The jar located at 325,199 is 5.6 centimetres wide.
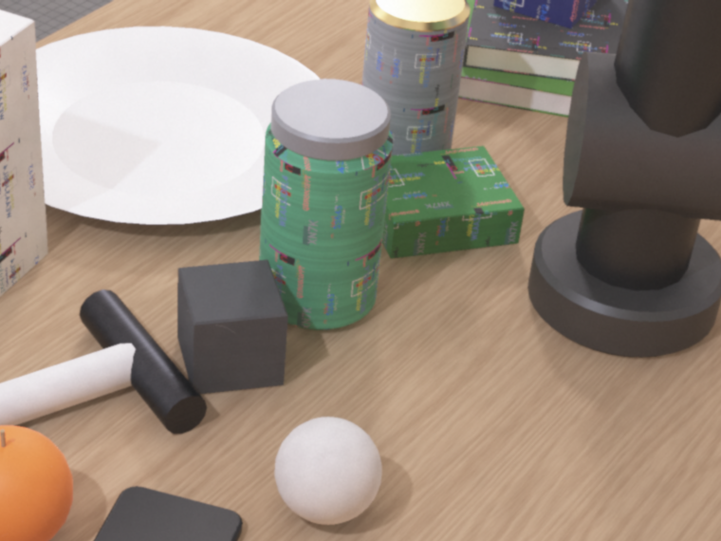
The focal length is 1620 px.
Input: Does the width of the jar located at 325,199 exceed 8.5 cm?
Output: no
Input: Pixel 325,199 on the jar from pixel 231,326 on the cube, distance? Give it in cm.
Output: 7.1 cm
